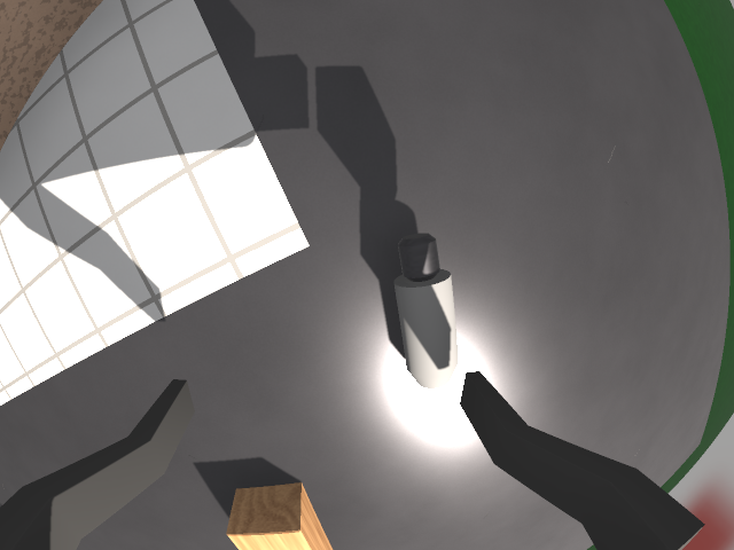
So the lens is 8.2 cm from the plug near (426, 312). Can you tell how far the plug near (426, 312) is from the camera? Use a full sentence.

Seen from the camera, the plug near (426, 312) lies at a depth of 8.2 cm.

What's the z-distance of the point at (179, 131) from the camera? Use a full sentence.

The point at (179, 131) is at a depth of 7.5 cm.

